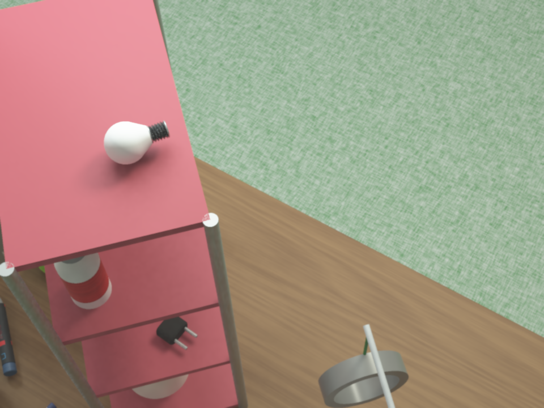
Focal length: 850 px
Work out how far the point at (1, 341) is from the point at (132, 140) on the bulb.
59.6 cm
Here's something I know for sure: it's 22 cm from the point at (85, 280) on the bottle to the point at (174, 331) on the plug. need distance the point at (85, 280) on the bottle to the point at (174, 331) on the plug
22 cm
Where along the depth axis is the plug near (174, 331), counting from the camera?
101.5 cm
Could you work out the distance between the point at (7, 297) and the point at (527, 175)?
139.2 cm
